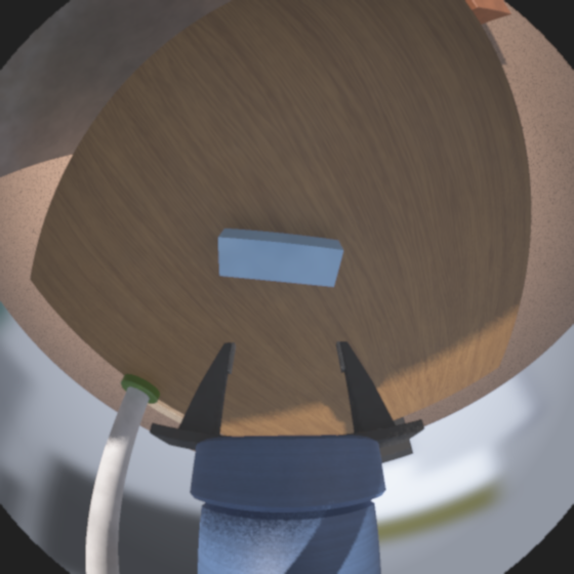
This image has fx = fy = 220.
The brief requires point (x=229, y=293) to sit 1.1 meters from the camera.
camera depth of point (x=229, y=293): 0.23 meters
